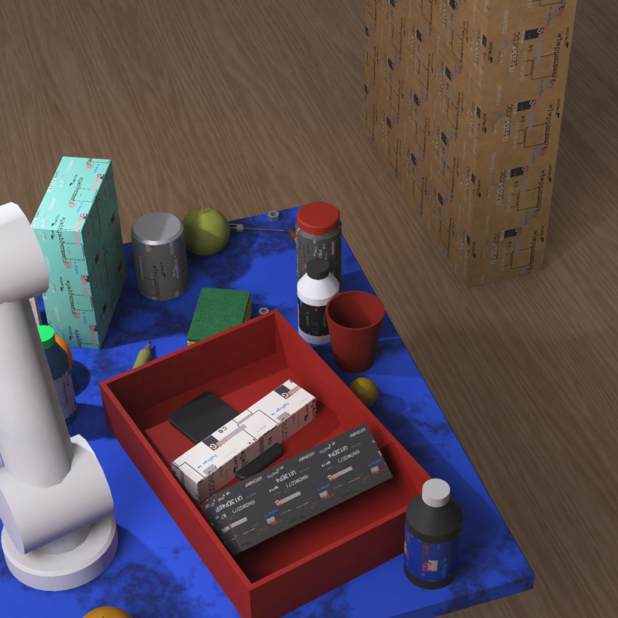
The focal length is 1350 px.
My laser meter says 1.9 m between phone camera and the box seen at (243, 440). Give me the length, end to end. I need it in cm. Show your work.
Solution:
Distance from the camera: about 190.0 cm (given)
Endpoints: (180, 486), (309, 393)
Size in pixels = sqrt((309 - 180)^2 + (486 - 393)^2) = 159 px
Physical size = distance from the camera * size in pixels / focal length = 190.0 * 159 / 1350 = 22.4 cm
